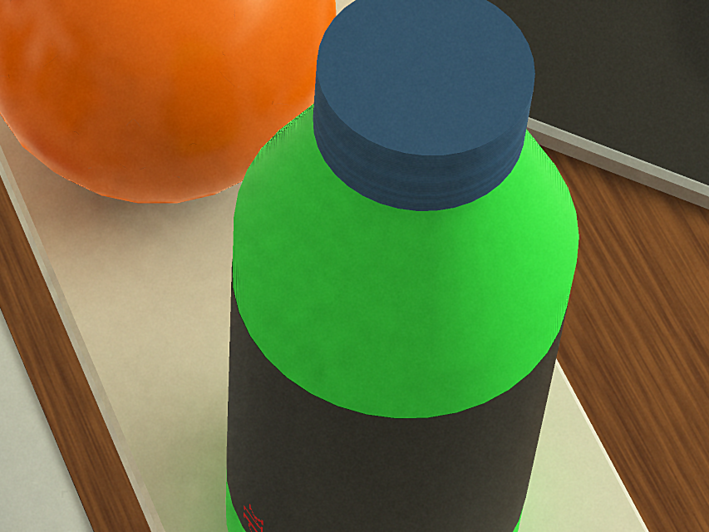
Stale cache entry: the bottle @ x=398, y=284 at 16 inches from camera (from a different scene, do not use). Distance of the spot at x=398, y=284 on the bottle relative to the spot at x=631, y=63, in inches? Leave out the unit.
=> 12.5
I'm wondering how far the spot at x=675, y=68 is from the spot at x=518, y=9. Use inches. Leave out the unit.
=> 1.7
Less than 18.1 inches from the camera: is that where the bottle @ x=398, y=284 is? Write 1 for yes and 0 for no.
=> 1
